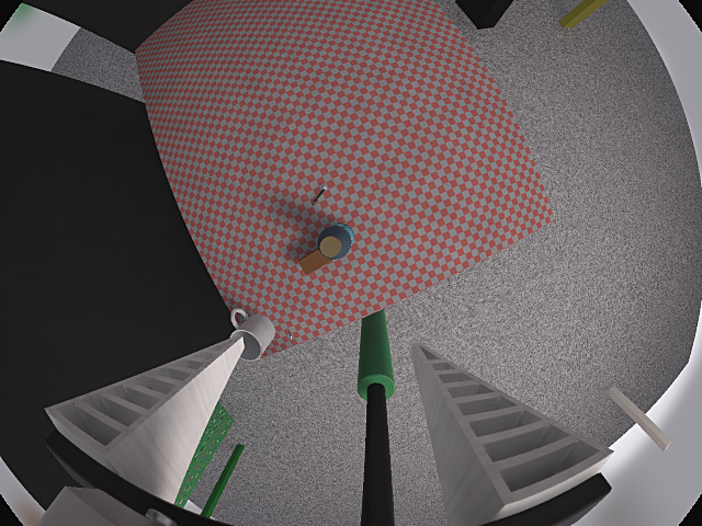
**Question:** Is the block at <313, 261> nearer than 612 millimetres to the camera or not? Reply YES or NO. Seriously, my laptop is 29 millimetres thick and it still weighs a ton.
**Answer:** YES

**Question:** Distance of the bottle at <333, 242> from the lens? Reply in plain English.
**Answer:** 371 millimetres, roughly.

